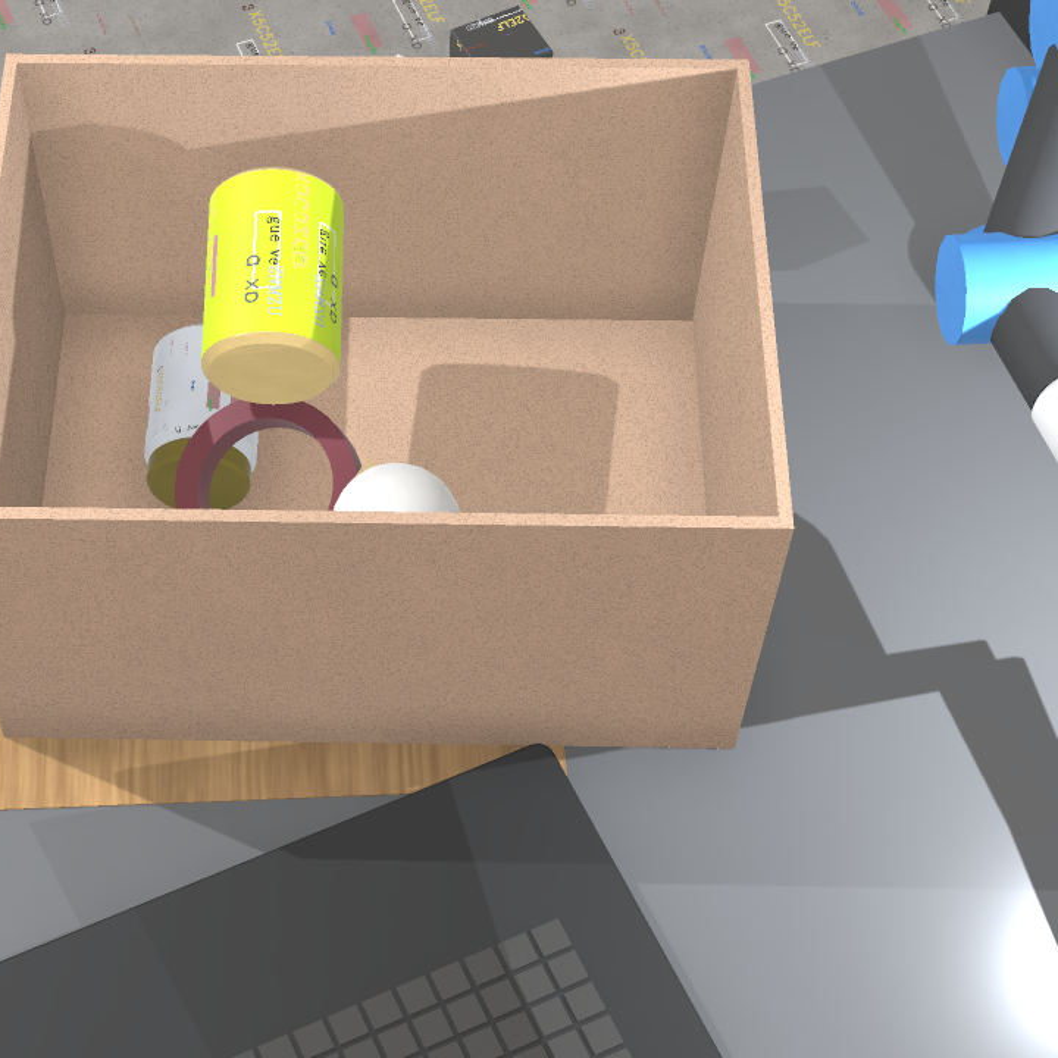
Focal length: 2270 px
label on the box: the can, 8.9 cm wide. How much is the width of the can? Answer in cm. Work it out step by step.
Real span = 8.9 cm, as given
Answer: 8.9 cm
